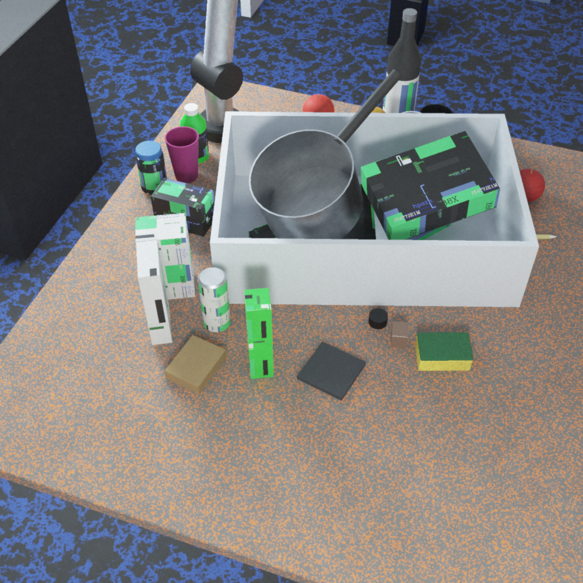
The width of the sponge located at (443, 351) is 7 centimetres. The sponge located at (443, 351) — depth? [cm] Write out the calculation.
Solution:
Real span = 7.0 cm (from the question)
Opposite edges: (444, 332), (444, 370)
Apparent span = 370 - 332 = 38 px
Focal length: about 810 px
Distance from the camera = focal length * real span / apparent span = 810 * 7.0 / 38 = 149.2 cm
